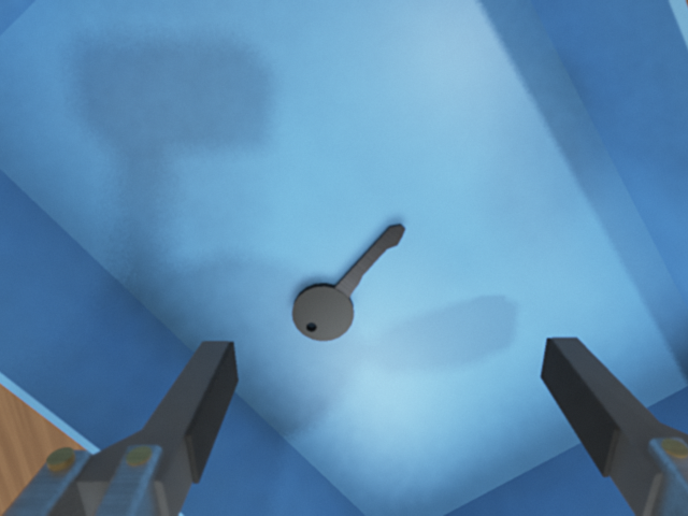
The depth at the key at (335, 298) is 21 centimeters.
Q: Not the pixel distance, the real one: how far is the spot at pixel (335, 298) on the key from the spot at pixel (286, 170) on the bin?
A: about 6.1 centimeters
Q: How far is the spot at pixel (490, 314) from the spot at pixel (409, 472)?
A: about 10.7 centimeters
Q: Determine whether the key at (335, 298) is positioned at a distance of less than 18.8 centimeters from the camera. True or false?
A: false
